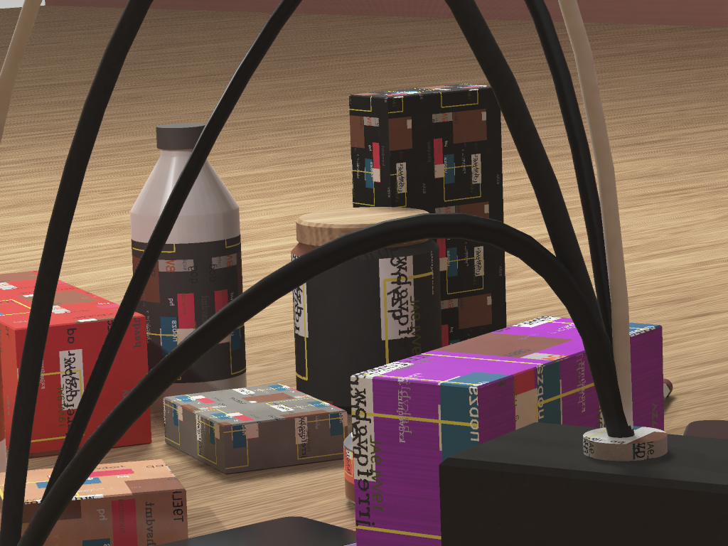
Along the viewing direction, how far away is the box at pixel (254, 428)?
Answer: Around 1.444 m
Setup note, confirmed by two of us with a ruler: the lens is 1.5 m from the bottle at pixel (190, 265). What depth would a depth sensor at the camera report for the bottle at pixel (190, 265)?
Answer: 1.5 m
